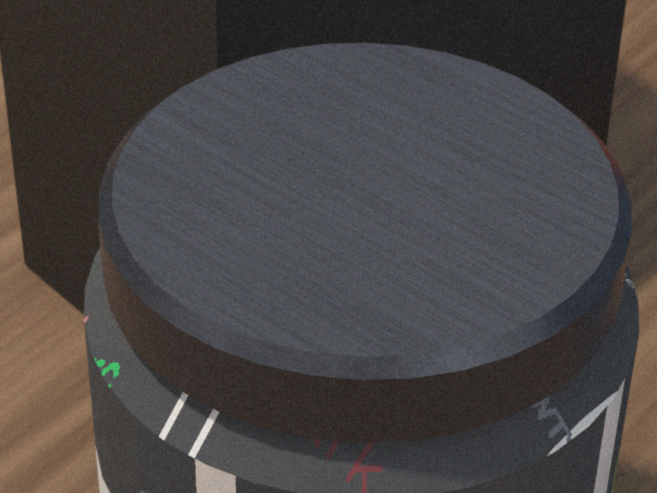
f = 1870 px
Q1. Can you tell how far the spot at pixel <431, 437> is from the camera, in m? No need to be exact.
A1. 0.24

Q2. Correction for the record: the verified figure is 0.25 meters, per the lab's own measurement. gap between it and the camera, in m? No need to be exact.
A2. 0.25

